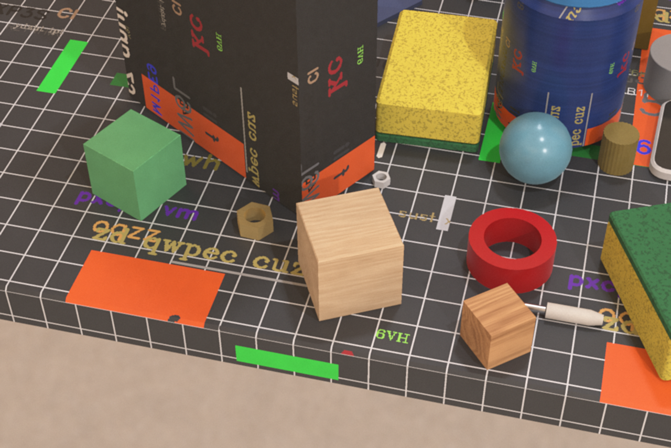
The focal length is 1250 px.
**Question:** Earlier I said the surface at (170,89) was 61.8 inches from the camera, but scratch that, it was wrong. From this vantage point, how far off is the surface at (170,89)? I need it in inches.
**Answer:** 30.3 inches

